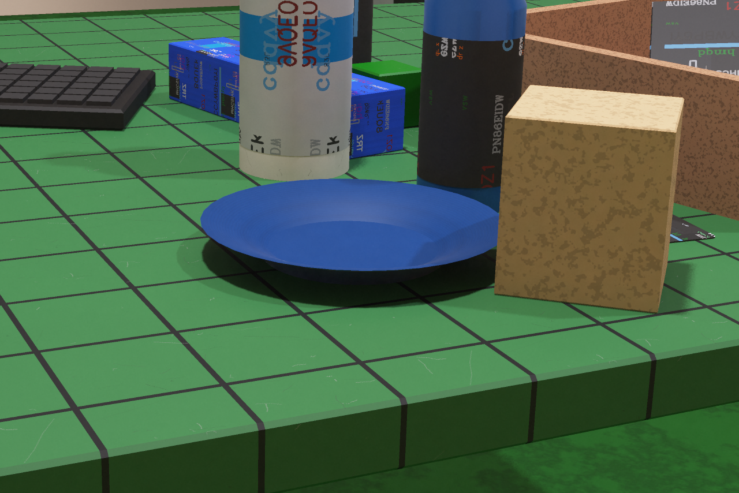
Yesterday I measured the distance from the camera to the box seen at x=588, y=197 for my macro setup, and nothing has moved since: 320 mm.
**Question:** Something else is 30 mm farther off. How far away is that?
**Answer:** 350 mm

